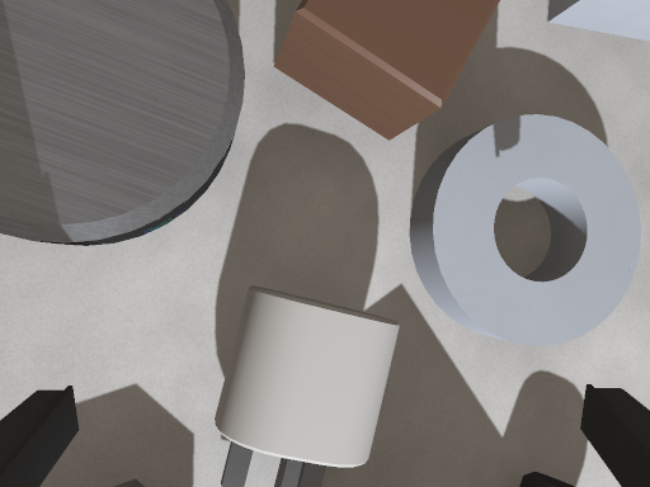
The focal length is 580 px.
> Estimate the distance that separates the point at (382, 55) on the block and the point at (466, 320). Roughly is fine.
The straight-line distance between the point at (382, 55) on the block and the point at (466, 320) is 3 inches.
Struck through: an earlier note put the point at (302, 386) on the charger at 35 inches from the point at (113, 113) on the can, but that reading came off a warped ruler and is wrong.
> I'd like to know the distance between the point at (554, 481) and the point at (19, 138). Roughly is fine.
A string stretched from the point at (554, 481) to the point at (19, 138) would measure 7 inches.
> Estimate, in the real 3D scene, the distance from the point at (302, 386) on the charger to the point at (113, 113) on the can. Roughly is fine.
Going straight from the point at (302, 386) on the charger to the point at (113, 113) on the can covers 3 inches.
